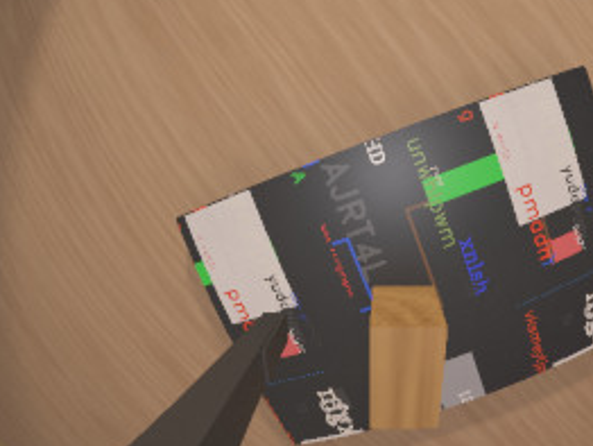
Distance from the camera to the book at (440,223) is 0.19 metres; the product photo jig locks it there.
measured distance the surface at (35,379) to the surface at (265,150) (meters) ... 0.37
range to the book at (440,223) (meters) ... 0.19
